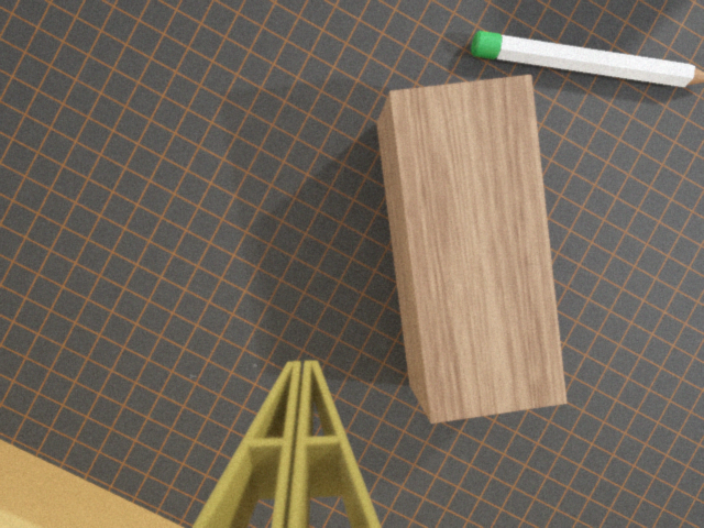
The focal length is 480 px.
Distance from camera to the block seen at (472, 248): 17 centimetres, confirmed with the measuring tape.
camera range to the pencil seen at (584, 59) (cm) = 20.5
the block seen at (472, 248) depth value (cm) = 17
